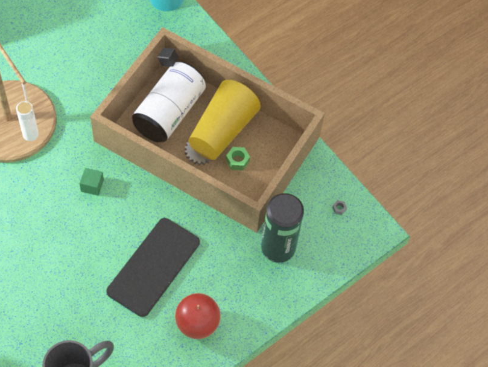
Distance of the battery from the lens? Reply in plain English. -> The depth is 4.7 ft.
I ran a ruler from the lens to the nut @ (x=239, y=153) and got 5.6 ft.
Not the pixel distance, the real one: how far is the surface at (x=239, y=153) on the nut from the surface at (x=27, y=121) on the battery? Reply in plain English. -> Straight line: 1.3 ft.
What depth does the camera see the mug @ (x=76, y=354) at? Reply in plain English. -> Depth: 4.9 ft.
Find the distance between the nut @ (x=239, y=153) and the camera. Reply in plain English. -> 5.6 ft from the camera.
